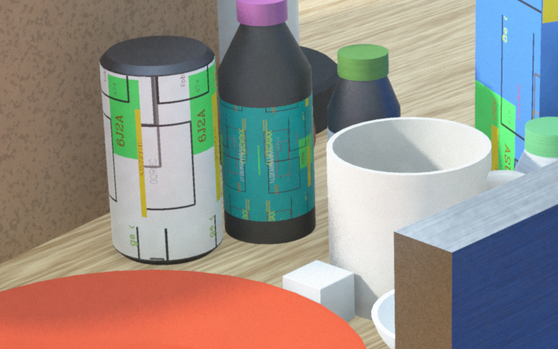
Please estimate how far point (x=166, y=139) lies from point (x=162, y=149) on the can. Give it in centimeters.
0.6 cm
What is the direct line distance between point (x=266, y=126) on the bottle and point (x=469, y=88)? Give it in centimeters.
31.9 cm
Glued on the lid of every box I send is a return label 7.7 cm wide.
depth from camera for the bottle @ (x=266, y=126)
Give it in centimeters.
106.1 cm
